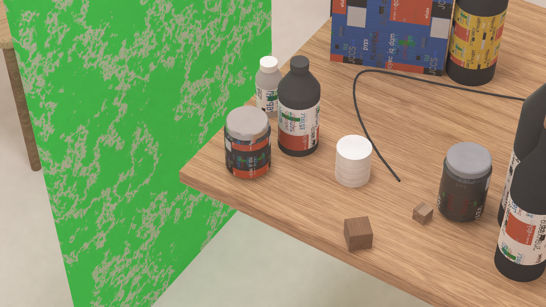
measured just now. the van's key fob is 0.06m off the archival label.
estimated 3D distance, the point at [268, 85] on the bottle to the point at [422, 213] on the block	0.34m
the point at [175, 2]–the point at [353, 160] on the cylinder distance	0.63m
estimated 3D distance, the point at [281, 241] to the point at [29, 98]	1.02m
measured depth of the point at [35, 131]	1.87m
